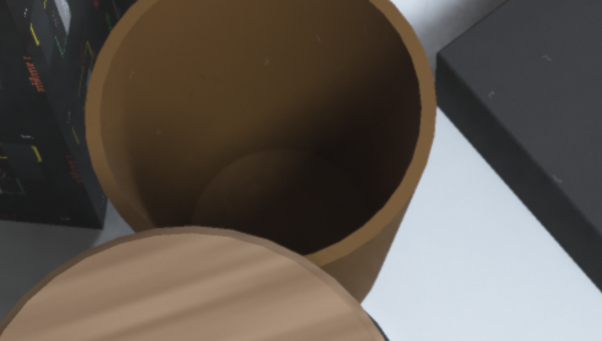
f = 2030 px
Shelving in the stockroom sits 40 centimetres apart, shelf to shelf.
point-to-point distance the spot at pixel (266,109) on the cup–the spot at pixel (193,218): 3.3 centimetres
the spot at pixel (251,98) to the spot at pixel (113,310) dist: 12.7 centimetres
